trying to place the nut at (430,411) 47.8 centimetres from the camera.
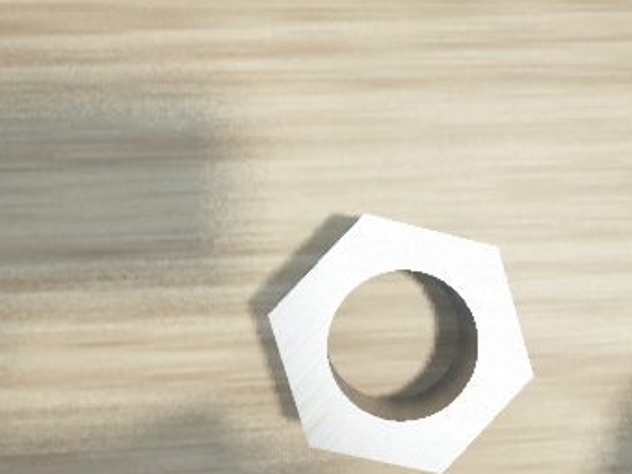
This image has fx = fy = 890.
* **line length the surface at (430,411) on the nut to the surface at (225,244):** 4.8 centimetres
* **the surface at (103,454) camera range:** 16.2 centimetres
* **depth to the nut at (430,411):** 14.5 centimetres
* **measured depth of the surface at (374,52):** 16.3 centimetres
